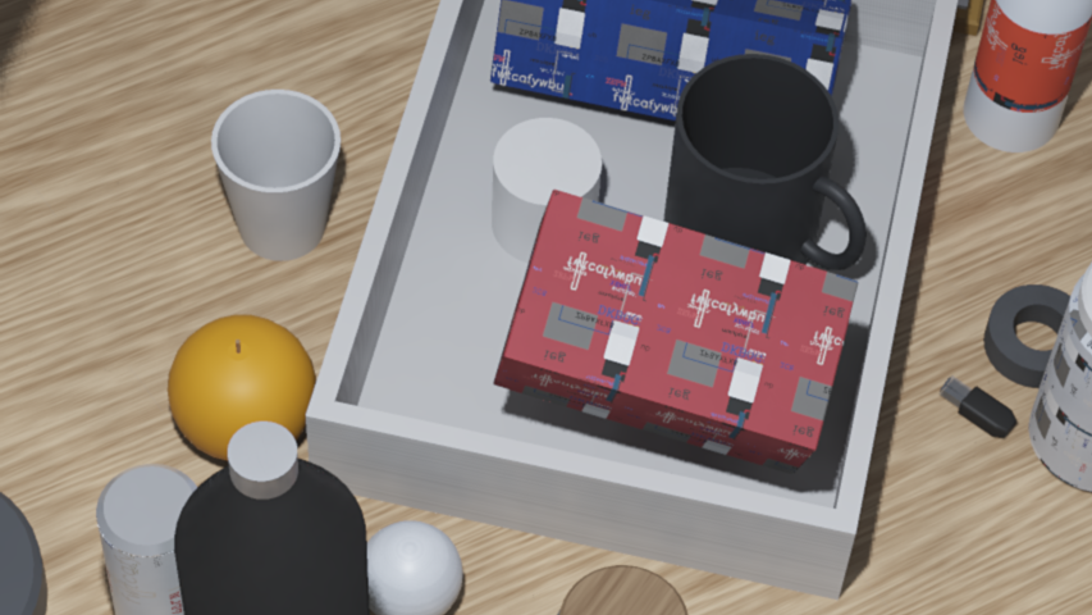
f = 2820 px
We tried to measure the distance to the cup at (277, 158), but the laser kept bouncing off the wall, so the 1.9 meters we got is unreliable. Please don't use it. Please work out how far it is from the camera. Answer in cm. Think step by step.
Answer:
True span ~ 9.8 cm
Opposite edges: (259, 92), (312, 249)
Span in the image = sqrt((312 - 259)**2 + (249 - 92)**2) = 166 px
Depth = focal length * true span / span in the image = 2820 * 9.8 / 166 = 166.5 cm
